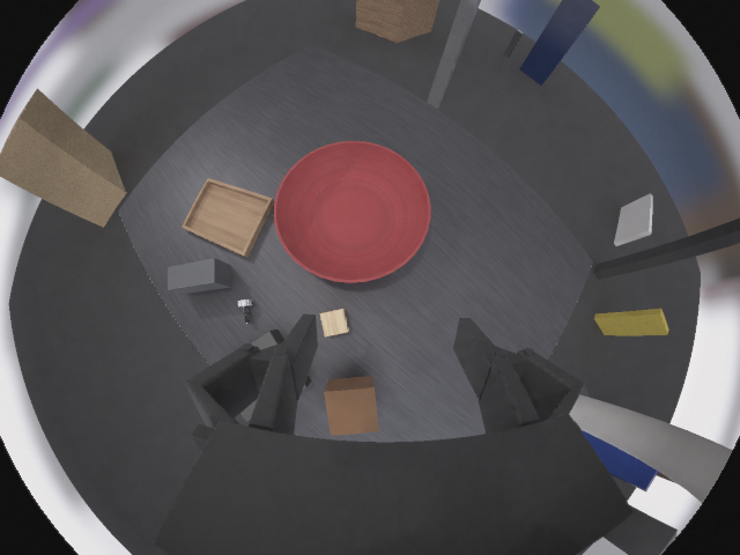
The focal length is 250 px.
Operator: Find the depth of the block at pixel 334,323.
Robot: 0.276m
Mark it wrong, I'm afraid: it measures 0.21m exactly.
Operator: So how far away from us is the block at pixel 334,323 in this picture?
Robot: 0.21m
